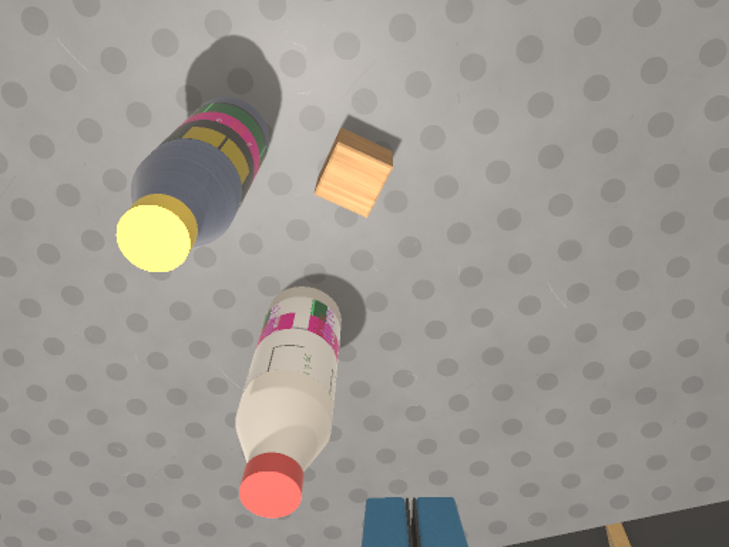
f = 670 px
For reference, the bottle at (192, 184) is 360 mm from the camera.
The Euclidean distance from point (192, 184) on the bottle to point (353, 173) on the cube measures 145 mm.
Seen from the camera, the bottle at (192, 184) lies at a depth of 360 mm.
